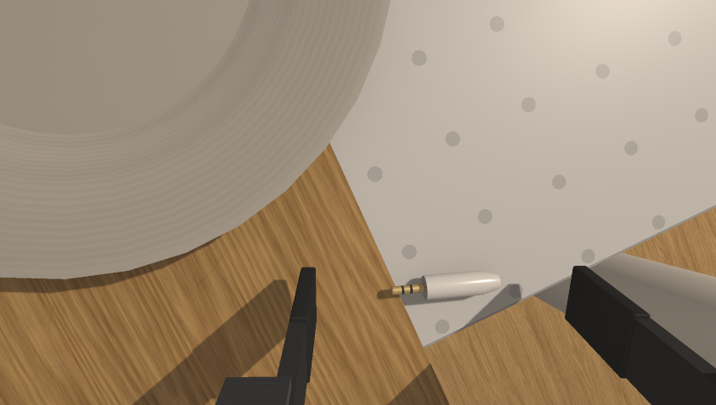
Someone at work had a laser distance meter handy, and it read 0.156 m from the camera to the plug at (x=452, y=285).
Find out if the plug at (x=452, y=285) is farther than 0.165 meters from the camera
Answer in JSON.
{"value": false}
